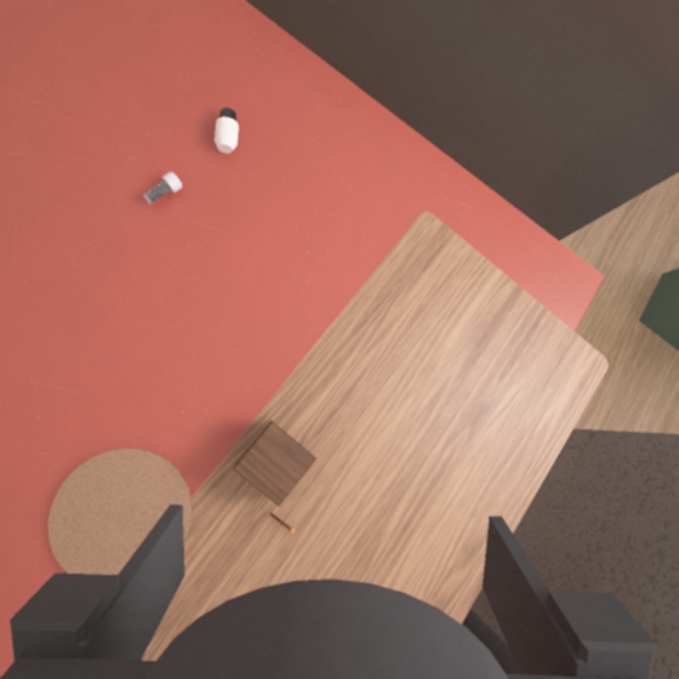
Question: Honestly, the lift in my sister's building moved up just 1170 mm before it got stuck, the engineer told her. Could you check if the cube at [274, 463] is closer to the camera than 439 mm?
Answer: yes

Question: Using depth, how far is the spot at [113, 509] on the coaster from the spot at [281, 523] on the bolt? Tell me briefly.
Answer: I get 131 mm.

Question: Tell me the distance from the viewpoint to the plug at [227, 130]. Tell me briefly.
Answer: Estimated at 380 mm.

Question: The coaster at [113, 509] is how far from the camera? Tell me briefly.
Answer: Its depth is about 326 mm.

